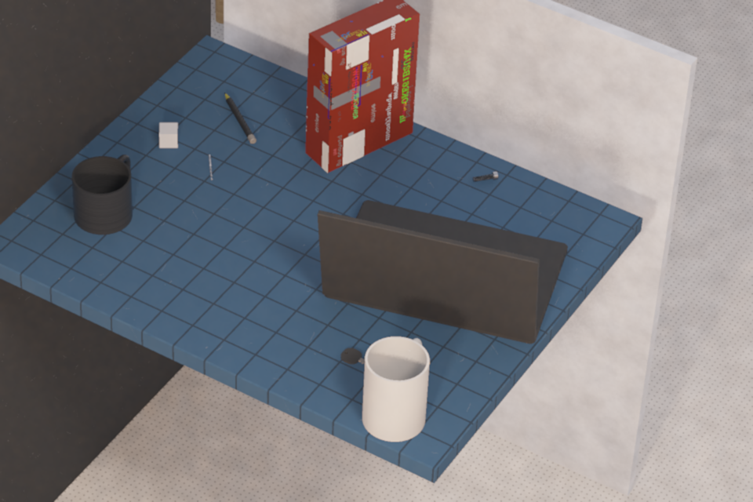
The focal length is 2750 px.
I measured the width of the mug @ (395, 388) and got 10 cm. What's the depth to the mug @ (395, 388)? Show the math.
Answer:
True size ≈ 10.0 cm (your figure)
Edge pixels: (364, 387), (427, 390)
Size in pixels = √((427 - 364)² + (390 - 387)²) = 63 px
Distance = focal length × true size / size in pixels = 2750 × 10.0 / 63 = 436.5 cm
